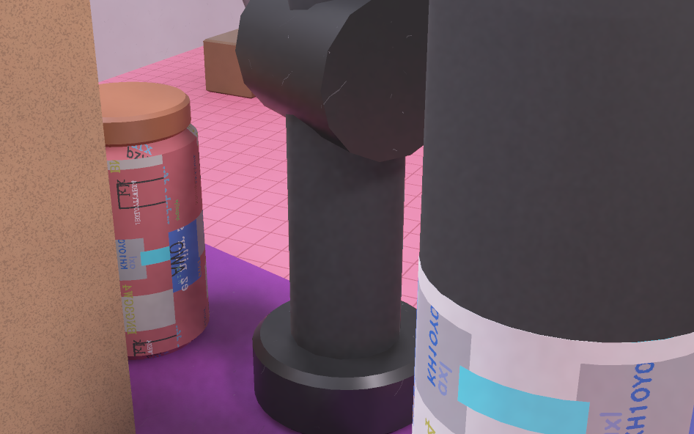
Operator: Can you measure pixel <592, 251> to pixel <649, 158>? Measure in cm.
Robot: Measured in 3D, the distance from pixel <592, 251> to pixel <649, 158> is 2.5 centimeters.
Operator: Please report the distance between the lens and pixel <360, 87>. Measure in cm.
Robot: Pixel <360, 87> is at a depth of 37 centimeters.
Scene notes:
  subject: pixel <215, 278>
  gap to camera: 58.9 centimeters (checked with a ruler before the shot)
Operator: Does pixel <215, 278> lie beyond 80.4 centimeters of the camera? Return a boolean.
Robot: false
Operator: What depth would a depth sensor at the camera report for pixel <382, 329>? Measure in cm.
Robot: Along the camera's viewing axis, pixel <382, 329> is 43.8 centimeters out.
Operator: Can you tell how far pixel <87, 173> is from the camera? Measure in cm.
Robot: Along the camera's viewing axis, pixel <87, 173> is 37.9 centimeters out.
